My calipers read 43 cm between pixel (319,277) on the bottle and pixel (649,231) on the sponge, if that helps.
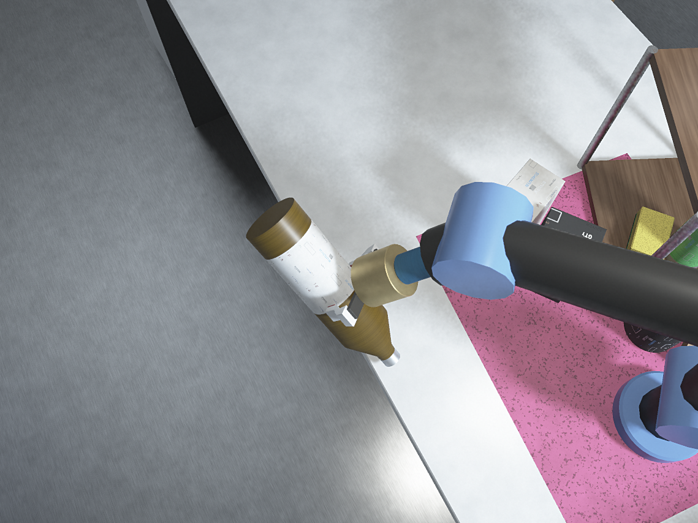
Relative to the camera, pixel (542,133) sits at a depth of 88.8 cm.
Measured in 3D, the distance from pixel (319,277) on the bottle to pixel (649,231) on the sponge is 43 cm.
